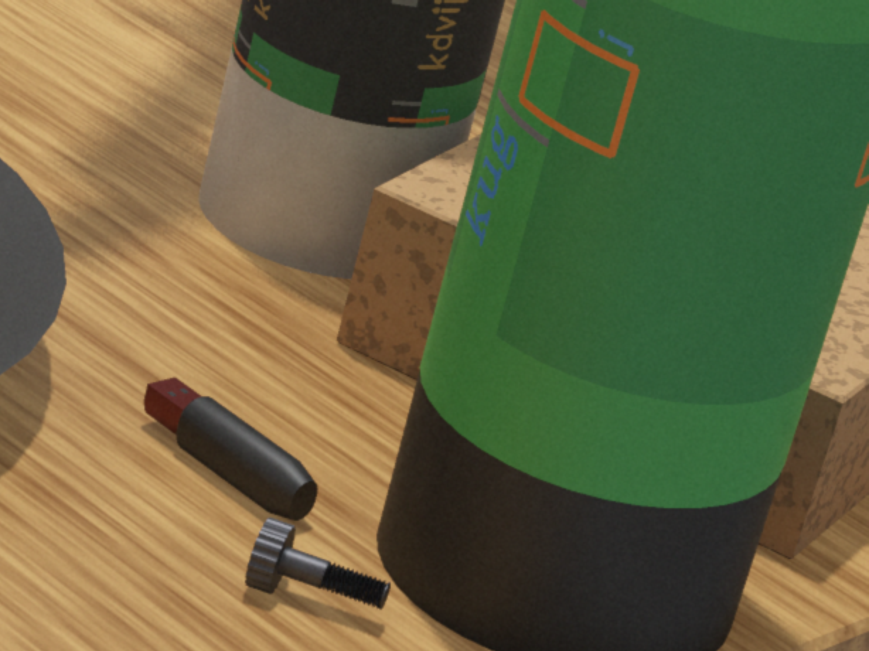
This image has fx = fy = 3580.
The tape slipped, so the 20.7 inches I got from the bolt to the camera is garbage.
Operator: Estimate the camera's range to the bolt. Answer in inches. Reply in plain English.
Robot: Approximately 27.8 inches.
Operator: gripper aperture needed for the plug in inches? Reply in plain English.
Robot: 0.5 inches wide.
